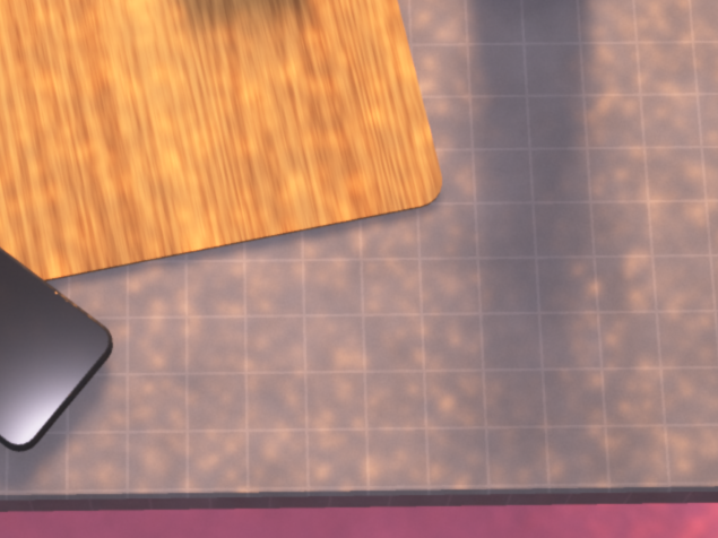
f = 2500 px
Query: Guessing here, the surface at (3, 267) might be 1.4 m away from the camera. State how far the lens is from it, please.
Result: I'd say 1.187 m.
